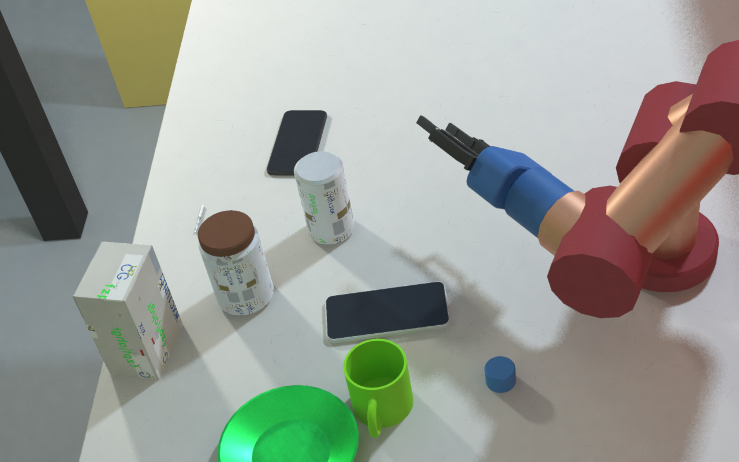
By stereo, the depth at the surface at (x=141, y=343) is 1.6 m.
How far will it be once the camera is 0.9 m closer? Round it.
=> 0.7 m
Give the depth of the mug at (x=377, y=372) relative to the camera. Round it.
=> 1.6 m
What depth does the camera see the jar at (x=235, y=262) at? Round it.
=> 1.6 m
